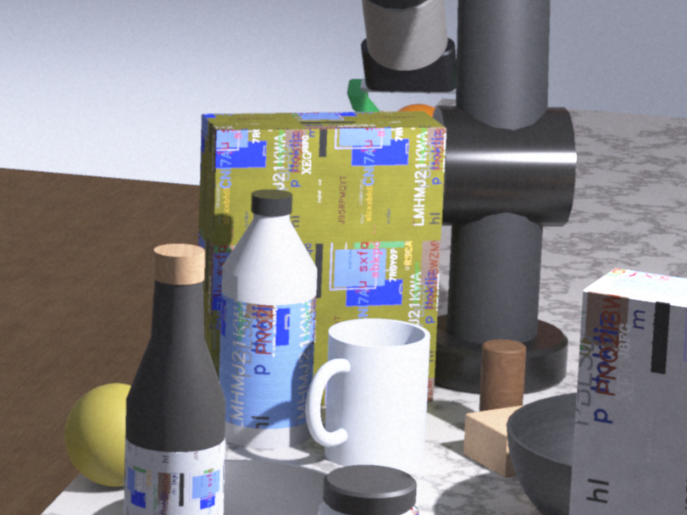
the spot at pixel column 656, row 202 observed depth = 2.79 m.
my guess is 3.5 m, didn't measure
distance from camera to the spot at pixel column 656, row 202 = 2.79 m.
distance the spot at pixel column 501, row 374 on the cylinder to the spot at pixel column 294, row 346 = 0.16 m.
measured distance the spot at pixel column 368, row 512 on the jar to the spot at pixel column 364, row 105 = 0.99 m.
